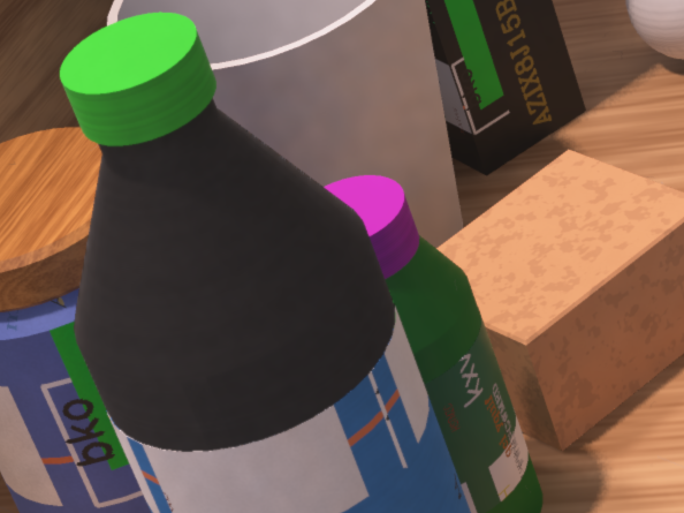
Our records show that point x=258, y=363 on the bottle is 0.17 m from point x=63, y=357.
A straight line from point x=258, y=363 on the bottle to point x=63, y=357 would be 0.17 m long.
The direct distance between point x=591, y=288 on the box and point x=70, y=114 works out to 0.24 m.
